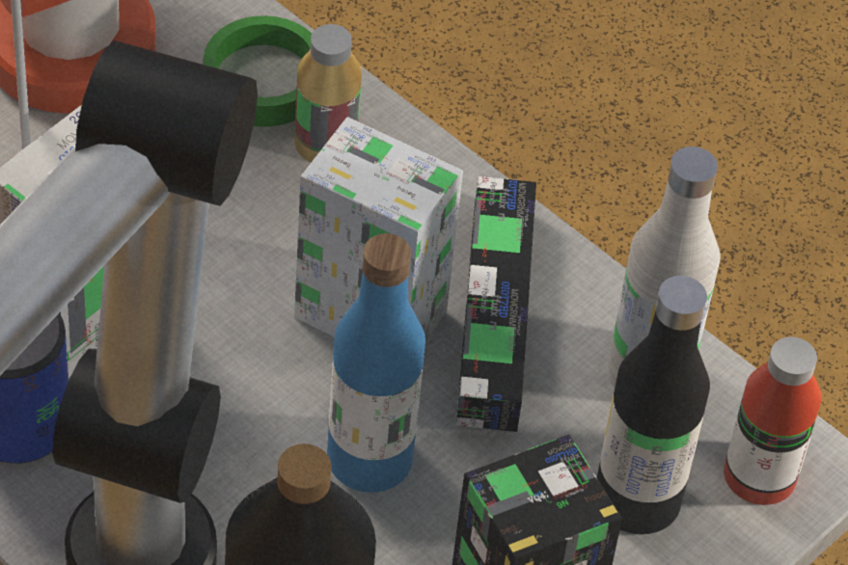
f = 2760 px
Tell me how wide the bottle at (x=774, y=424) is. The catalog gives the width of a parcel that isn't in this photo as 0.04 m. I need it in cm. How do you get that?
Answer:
Depth ≈ 183.4 cm
Edges: (739, 410), (811, 430)
Size in the image = √((811 − 739)² + (430 − 410)²) = 75 px
Actual size = depth × size in the image ÷ focal length = 183.4 × 75 ÷ 2760 = 5.0 cm
